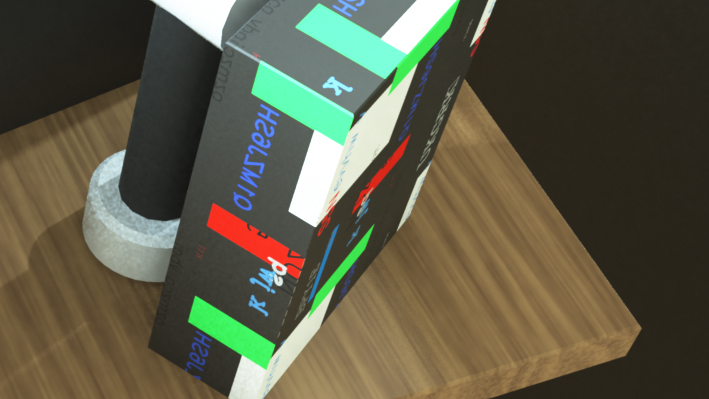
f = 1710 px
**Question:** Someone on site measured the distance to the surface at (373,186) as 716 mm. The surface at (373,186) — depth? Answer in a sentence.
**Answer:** The depth is 716 mm.

